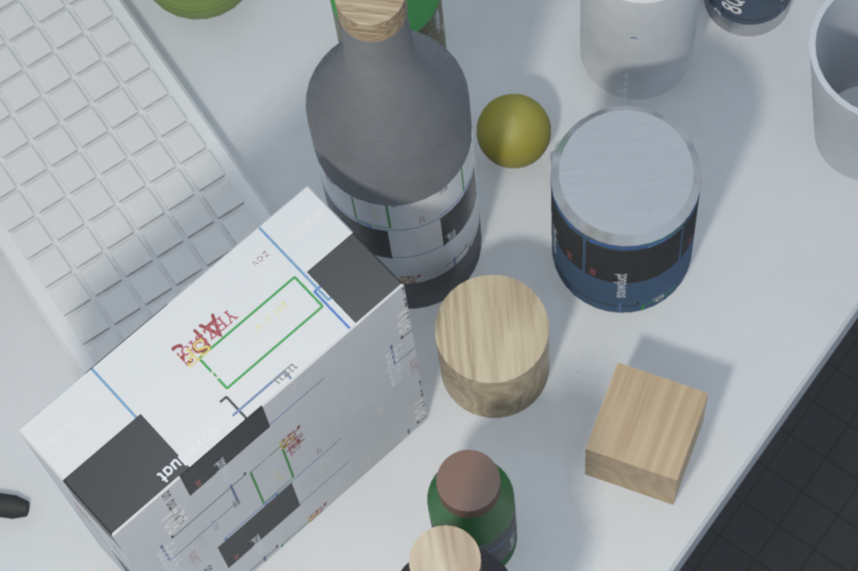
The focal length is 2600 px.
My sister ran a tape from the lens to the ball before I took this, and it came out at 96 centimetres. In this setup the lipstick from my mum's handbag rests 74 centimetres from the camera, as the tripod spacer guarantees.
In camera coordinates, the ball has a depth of 96 centimetres.
